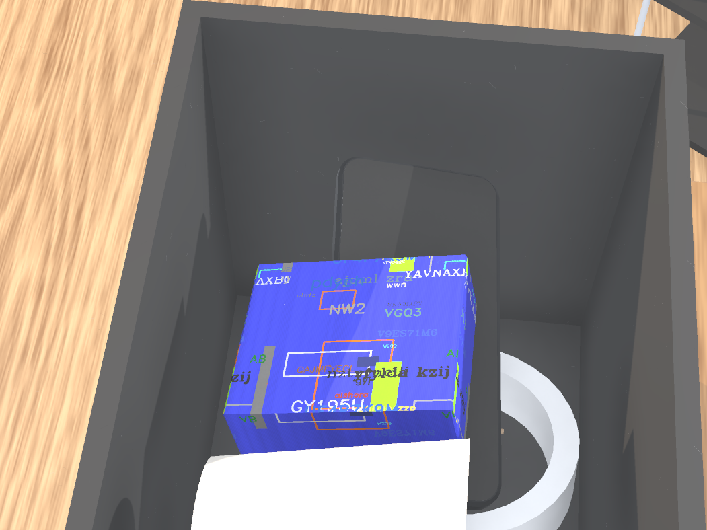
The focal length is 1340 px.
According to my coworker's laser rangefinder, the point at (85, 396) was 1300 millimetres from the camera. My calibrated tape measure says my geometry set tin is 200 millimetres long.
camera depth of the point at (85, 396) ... 1300 millimetres
